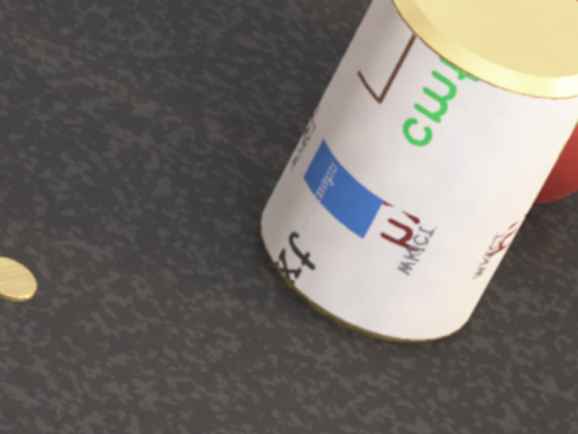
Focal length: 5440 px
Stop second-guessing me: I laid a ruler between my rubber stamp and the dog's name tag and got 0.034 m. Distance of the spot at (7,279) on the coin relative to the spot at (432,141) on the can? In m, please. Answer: 0.14
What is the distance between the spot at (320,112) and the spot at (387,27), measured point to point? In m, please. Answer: 0.05
